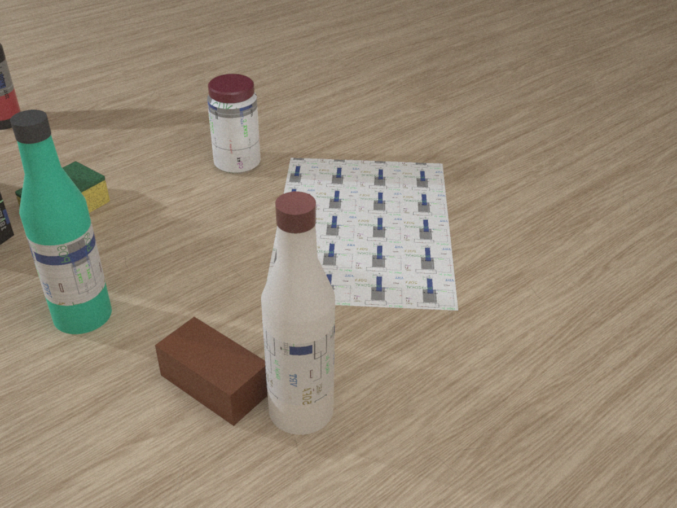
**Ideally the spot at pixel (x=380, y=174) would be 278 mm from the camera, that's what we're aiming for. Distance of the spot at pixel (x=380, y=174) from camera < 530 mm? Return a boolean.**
False

